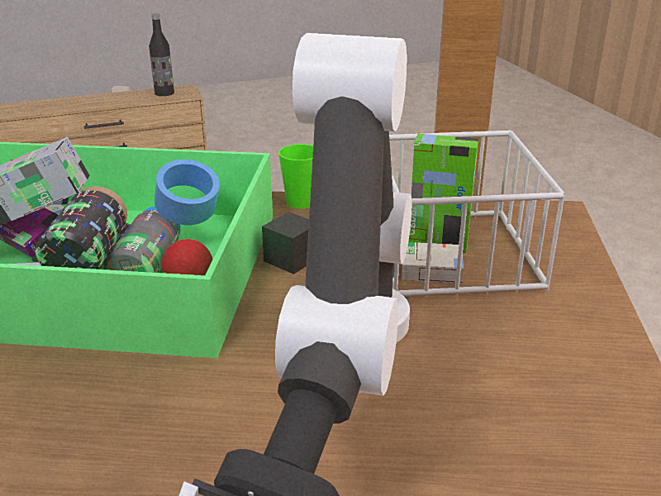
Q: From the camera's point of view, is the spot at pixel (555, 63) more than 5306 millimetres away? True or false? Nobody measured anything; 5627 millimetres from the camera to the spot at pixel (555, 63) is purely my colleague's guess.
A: False
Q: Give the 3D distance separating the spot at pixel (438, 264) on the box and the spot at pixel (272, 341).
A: 283 millimetres
